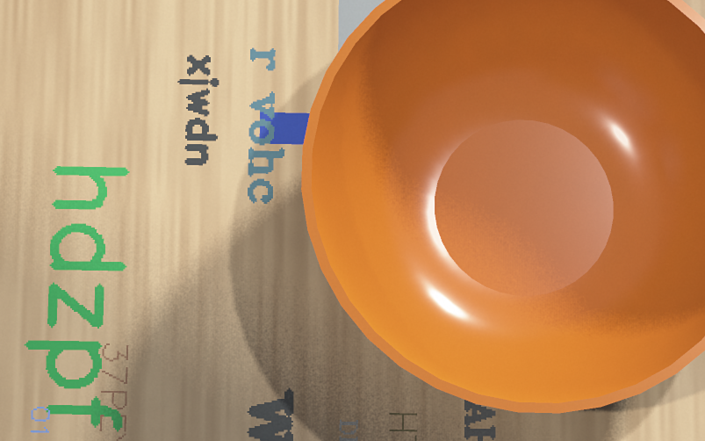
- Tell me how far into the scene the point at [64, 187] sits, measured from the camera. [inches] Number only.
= 31.3
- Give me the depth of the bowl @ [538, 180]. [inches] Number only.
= 31.4
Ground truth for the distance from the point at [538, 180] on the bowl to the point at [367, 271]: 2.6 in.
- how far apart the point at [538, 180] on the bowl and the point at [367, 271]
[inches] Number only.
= 2.6
